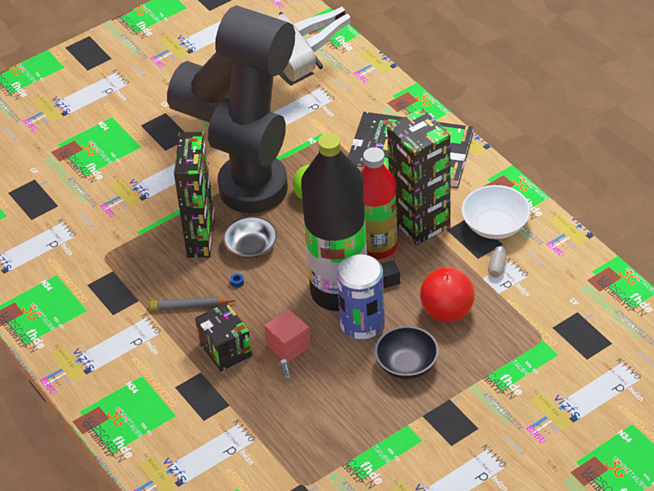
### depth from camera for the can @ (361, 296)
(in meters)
about 2.54m

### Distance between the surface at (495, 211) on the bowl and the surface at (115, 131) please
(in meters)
about 0.65m

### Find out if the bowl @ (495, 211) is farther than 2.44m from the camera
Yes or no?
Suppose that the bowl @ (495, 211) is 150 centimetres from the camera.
no

